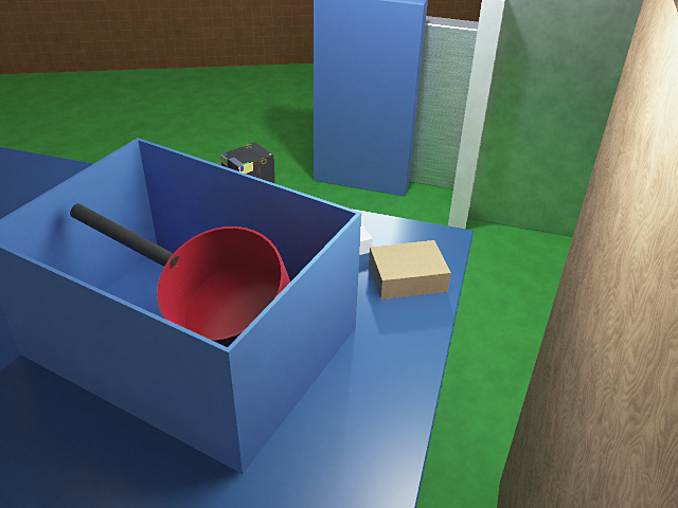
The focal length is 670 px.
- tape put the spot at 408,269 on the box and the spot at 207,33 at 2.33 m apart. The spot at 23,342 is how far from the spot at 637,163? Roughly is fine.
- Straight line: 0.69 m.
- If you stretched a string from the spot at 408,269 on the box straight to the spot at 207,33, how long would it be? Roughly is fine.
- That's given as 2.33 m.
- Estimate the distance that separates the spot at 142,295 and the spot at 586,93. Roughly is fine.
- I get 1.37 m.
